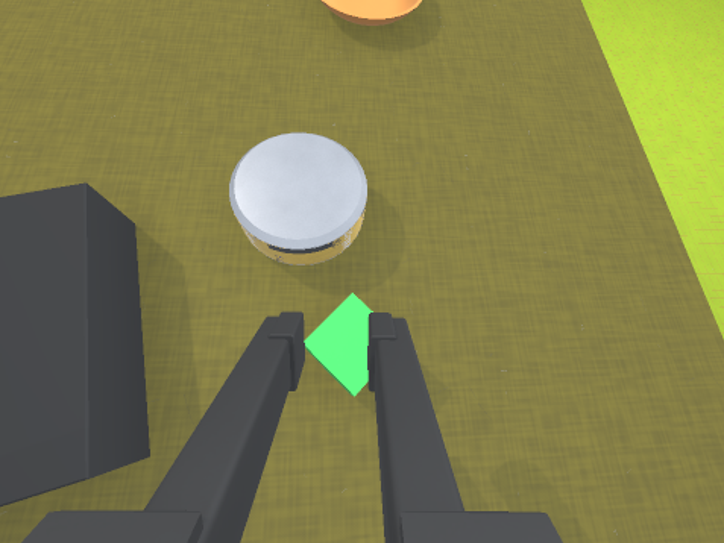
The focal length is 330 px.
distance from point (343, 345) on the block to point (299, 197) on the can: 91 millimetres
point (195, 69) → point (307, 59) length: 93 millimetres
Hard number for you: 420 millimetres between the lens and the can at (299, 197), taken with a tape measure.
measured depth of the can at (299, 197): 420 millimetres
